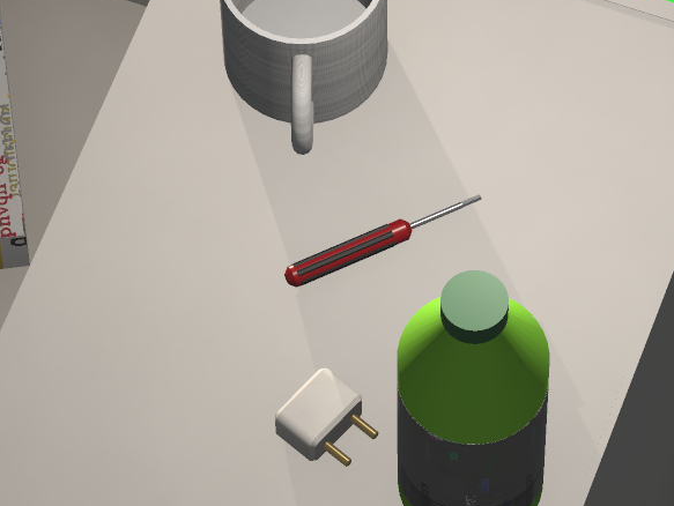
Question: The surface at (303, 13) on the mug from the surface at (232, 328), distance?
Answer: 0.18m

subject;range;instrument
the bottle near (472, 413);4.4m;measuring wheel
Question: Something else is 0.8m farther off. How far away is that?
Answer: 5.2m

